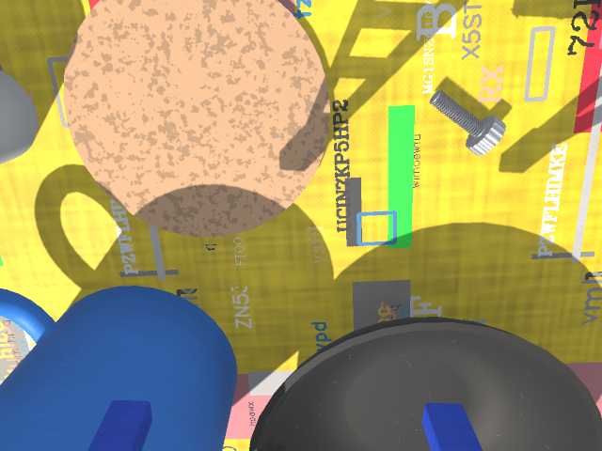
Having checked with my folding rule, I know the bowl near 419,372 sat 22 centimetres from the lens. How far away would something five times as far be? 110 centimetres.
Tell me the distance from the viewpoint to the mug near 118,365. 16.4 centimetres.
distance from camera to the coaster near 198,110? 18 centimetres.
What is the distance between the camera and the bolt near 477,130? 17.5 centimetres.
